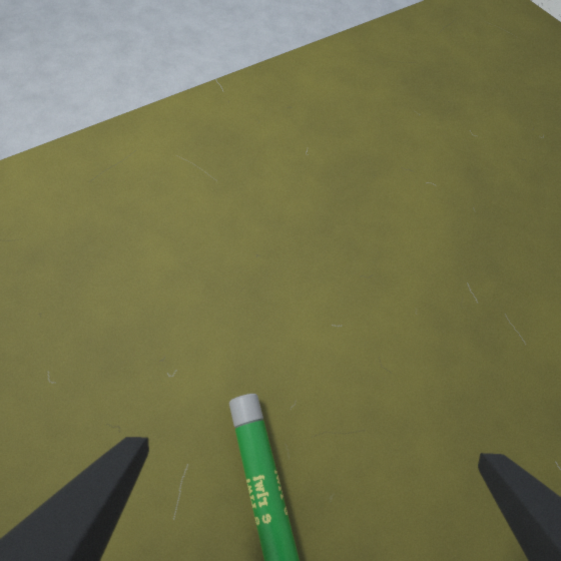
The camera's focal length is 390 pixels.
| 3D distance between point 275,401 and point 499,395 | 0.134 m |
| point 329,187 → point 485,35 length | 0.266 m |
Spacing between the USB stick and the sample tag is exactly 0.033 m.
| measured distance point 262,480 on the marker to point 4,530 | 0.12 m |
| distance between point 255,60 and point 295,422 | 1.393 m |
